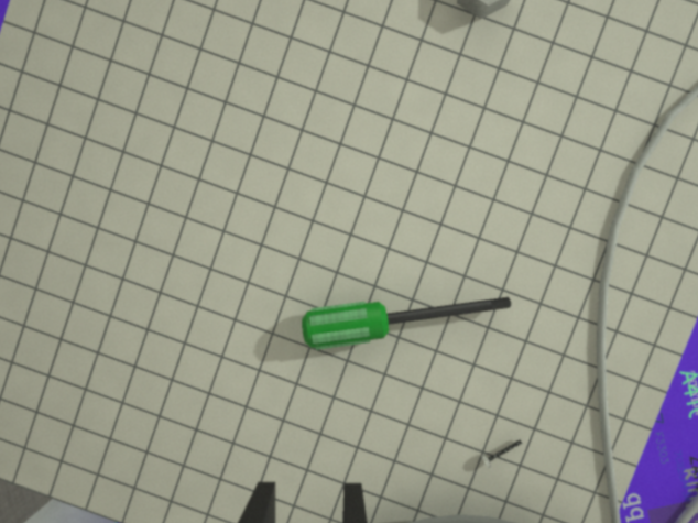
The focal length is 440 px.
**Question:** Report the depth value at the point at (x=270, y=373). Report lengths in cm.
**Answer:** about 23.9 cm

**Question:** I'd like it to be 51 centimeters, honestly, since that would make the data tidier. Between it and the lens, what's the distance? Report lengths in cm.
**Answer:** about 23.9 cm

